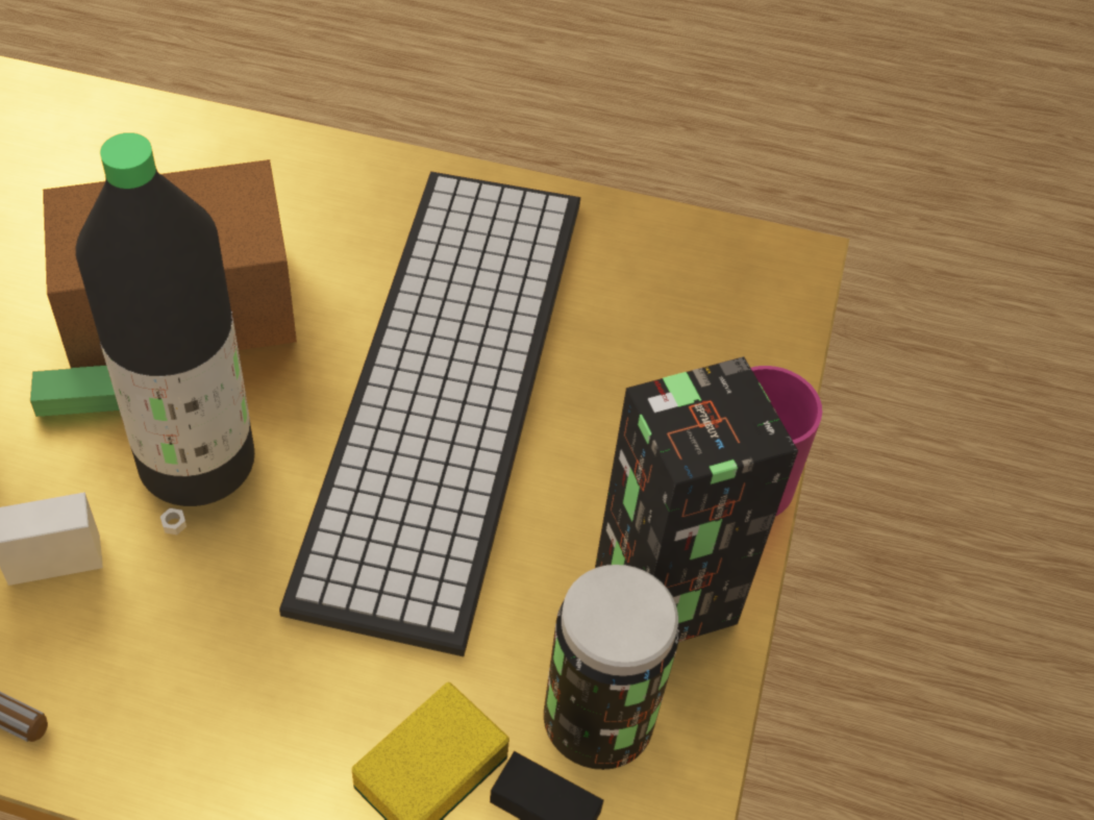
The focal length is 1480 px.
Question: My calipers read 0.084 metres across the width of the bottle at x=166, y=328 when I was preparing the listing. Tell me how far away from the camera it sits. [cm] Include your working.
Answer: True size ≈ 8.4 cm (from the question)
Opposite edges: (99, 337), (228, 300)
Size in the image = √((228 − 99)² + (337 − 300)²) = 134 px
Distance = focal length × true size ÷ size in the image = 1480 × 8.4 ÷ 134 = 92.8 cm
